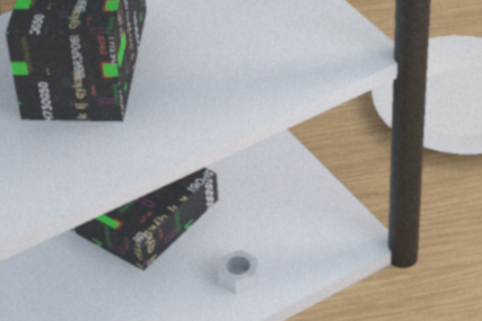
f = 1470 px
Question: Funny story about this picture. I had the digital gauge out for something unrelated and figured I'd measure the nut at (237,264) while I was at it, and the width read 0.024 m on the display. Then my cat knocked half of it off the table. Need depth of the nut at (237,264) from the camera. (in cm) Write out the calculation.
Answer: Actual span ≈ 2.4 cm (as stated)
Edge pixels: (218, 272), (257, 272)
Span in the image = 257 - 218 = 39 px
Distance from the camera = focal length × actual span / span in the image = 1470 × 2.4 / 39 = 90.5 cm
